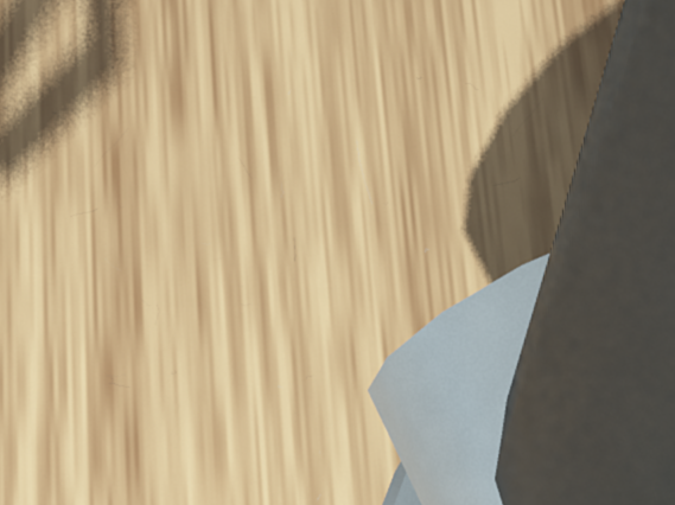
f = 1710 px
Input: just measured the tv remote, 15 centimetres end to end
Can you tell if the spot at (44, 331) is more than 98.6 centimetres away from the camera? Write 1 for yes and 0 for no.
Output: 0
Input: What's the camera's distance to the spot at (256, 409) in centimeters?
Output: 61.3 centimetres
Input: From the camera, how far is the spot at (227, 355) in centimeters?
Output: 62 centimetres
